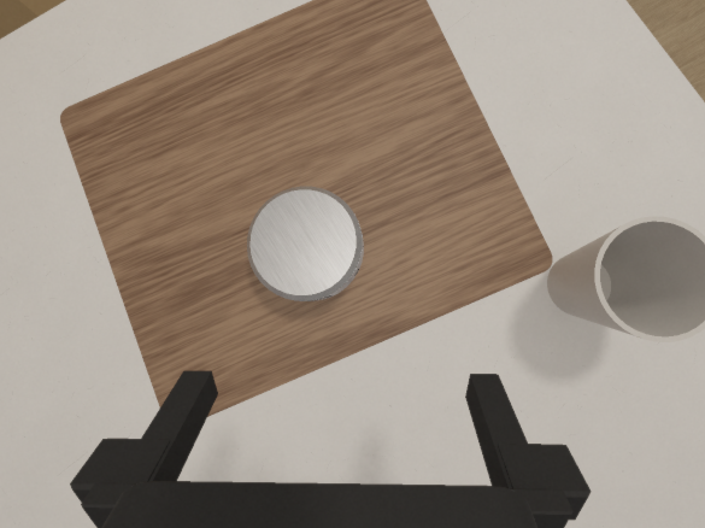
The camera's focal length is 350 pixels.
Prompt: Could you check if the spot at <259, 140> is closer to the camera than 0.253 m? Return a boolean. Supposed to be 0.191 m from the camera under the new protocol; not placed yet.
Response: false

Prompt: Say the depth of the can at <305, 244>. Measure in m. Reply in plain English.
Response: Seen from the camera, the can at <305, 244> lies at a depth of 0.251 m.

